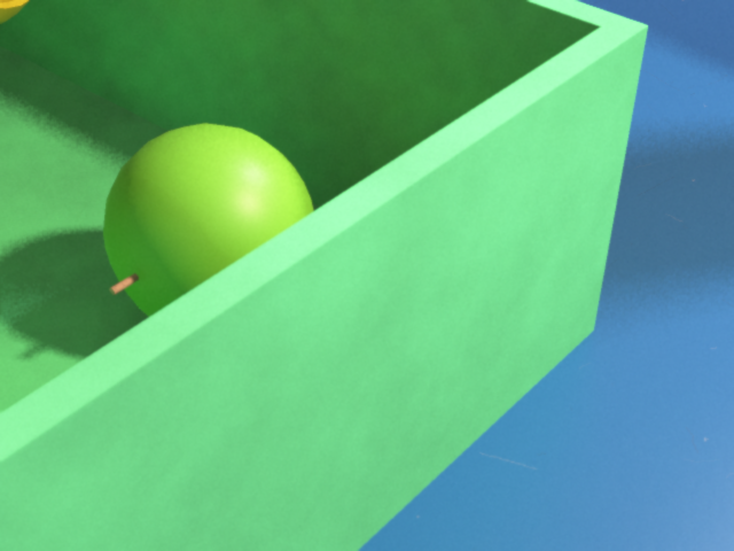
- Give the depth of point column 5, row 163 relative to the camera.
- Roughly 51.1 cm.
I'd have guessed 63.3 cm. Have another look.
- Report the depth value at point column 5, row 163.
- Roughly 51.1 cm.
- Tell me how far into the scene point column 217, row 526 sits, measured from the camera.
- Roughly 28.8 cm.
